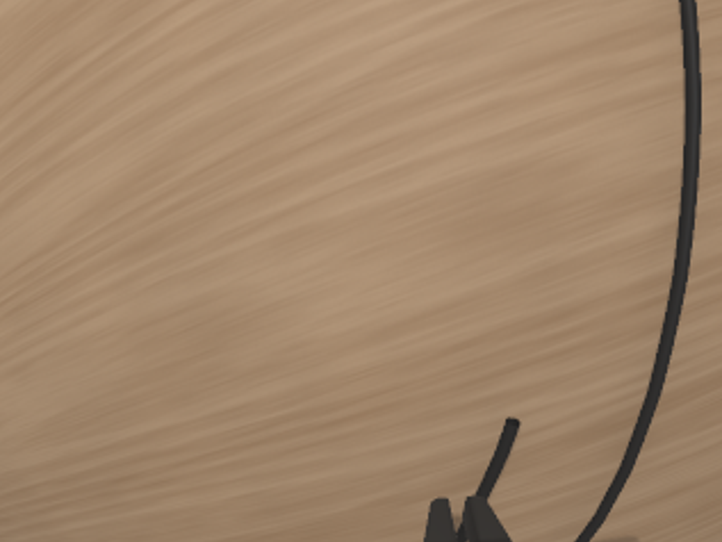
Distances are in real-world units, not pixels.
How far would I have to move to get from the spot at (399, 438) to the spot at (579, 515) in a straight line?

6.9 cm

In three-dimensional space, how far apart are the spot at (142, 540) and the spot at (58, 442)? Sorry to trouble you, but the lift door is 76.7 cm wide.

4.9 cm

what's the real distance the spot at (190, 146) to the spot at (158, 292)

4.1 cm

